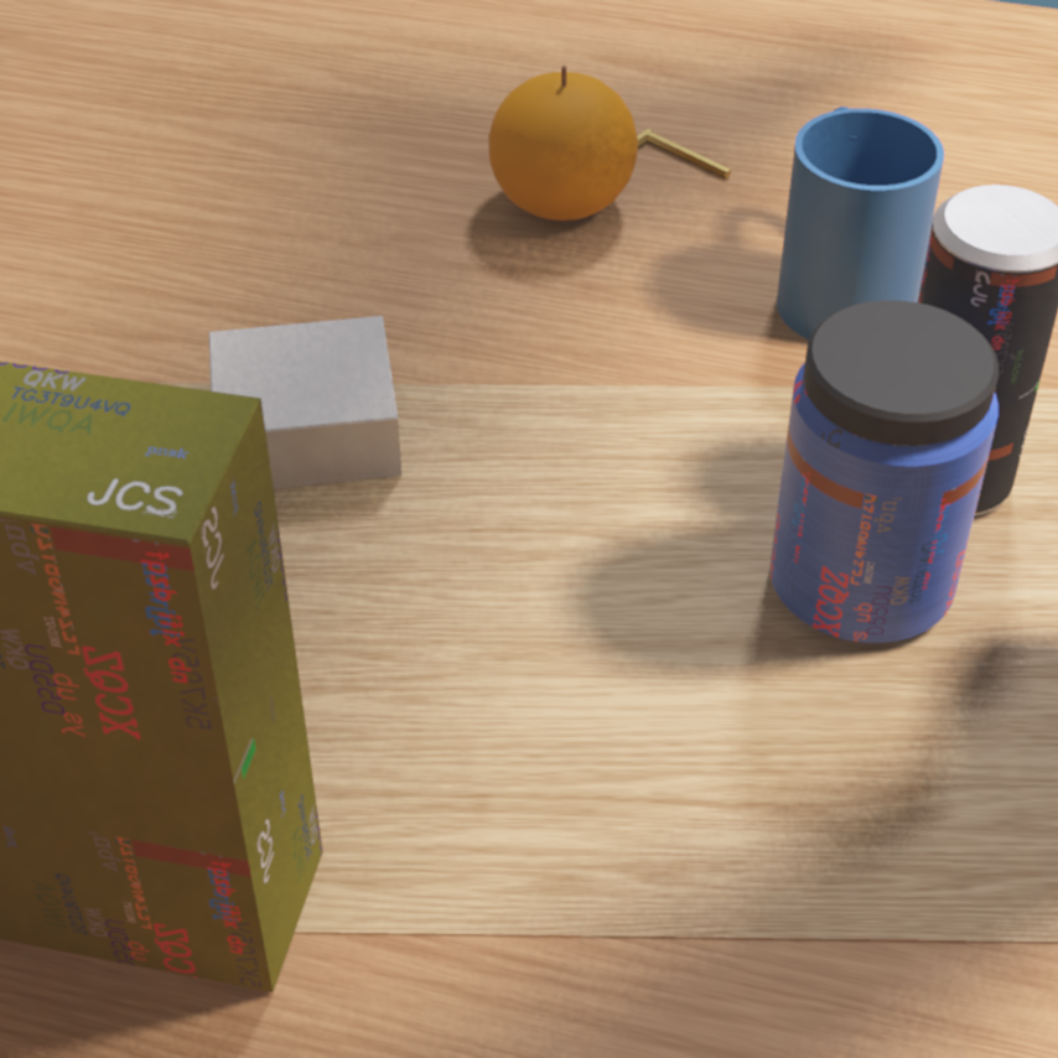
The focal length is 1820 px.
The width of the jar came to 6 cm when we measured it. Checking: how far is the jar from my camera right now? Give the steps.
Actual span = 6.0 cm (your figure)
Opposite edges: (784, 457), (980, 485)
Span in pixels = √((980 − 784)² + (485 − 457)²) = 198 px
Depth = focal length × actual span / span in pixels = 1820 × 6.0 / 198 = 55.2 cm
